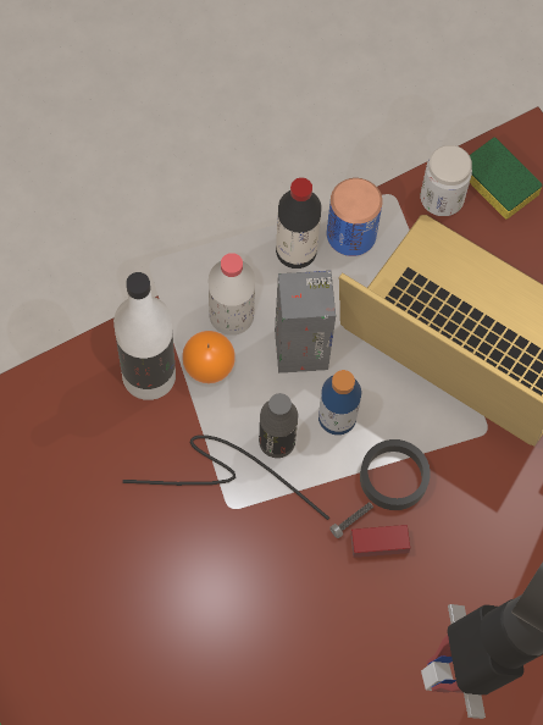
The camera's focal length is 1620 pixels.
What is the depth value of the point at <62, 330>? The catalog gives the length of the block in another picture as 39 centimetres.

Roughly 332 centimetres

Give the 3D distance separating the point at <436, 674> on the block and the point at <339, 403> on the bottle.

Roughly 46 centimetres

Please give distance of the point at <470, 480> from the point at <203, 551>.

Roughly 38 centimetres

